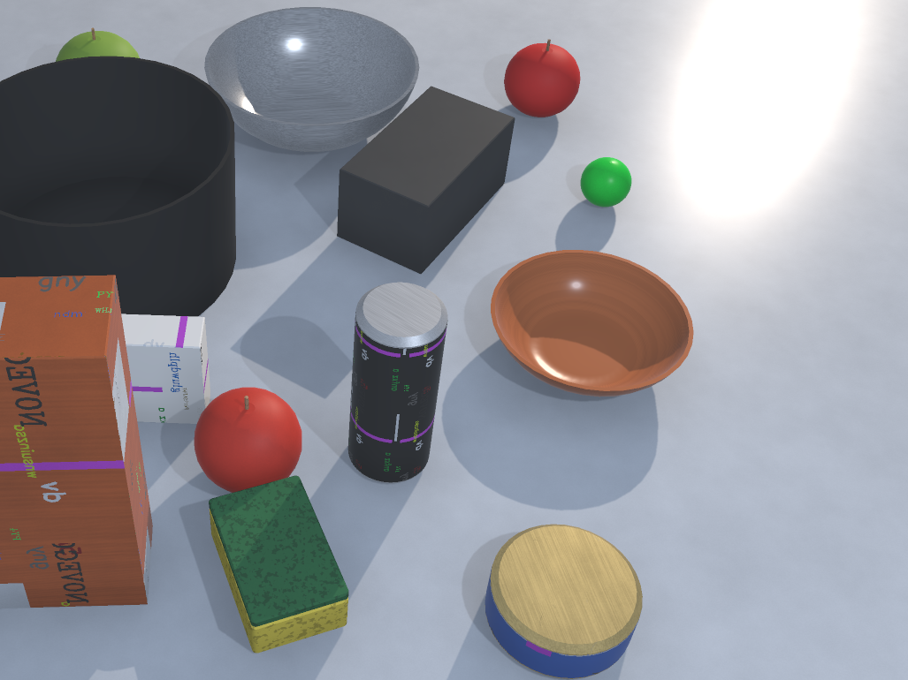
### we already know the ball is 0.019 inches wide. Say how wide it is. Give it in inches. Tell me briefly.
I think there's been a mix-up: it looks like 1.5 inches, not 0.019 inches.

